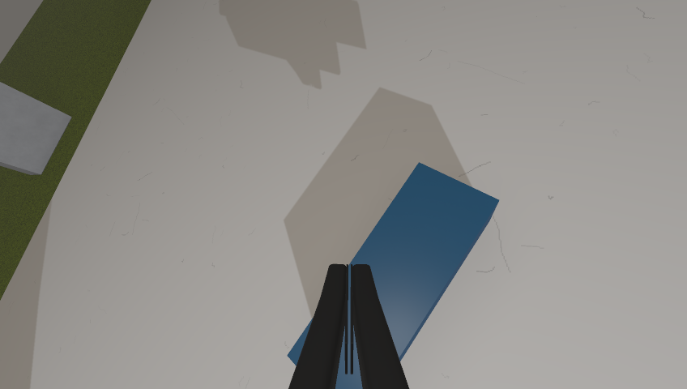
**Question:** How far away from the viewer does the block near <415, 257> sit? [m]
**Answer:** 0.152 metres

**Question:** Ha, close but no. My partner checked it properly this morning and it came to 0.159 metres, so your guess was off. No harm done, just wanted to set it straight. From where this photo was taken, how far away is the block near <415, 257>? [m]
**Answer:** 0.159 metres

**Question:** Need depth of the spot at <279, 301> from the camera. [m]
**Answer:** 0.229 metres

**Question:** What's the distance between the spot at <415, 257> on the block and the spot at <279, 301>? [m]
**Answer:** 0.13 metres

